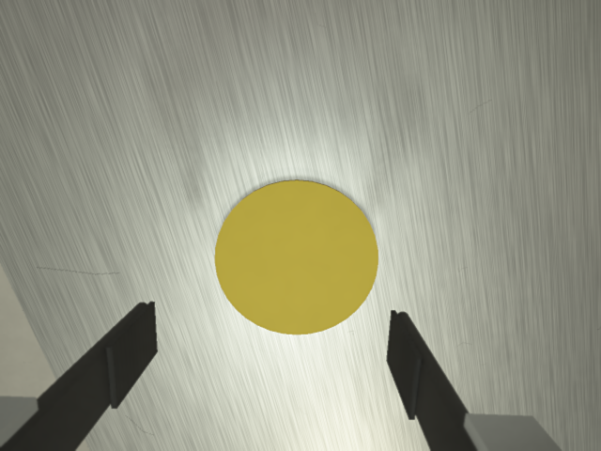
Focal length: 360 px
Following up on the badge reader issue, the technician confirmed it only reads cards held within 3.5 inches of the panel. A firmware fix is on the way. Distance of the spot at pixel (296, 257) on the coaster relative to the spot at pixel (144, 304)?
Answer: ~3.7 inches
